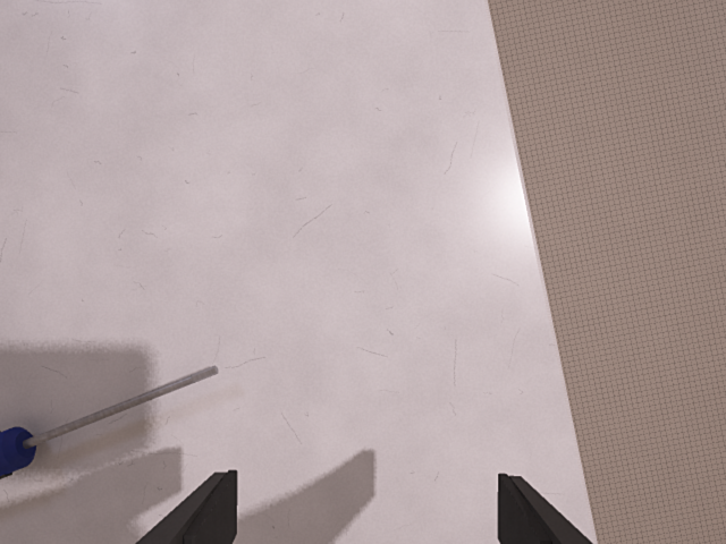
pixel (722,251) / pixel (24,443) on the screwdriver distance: 126.8 cm
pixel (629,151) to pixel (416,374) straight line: 107.7 cm
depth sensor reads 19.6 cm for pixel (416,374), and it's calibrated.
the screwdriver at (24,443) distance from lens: 19.1 cm
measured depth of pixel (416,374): 19.6 cm
